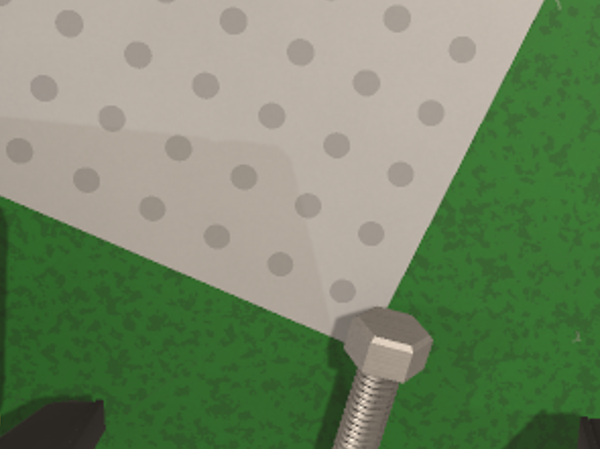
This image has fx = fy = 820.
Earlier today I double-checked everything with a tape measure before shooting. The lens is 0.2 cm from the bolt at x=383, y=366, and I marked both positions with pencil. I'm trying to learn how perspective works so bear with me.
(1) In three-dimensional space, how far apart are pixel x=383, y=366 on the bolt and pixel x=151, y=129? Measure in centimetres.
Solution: 5.5 cm
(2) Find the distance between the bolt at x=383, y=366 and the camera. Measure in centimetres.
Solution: 0.2 cm can't be right. It looks like about 14 cm.
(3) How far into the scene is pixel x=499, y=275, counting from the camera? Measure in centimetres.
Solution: 14.5 cm
